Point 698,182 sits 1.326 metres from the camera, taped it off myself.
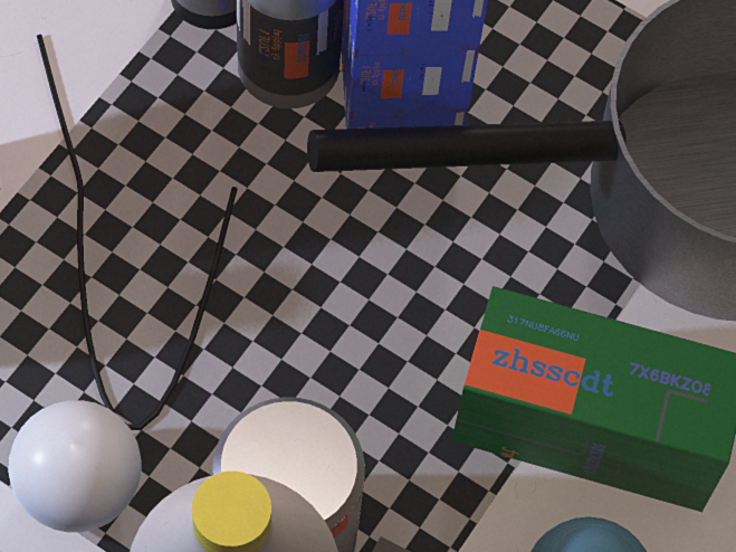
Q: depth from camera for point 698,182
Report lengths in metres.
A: 1.326 metres
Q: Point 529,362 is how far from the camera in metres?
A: Approximately 1.18 metres
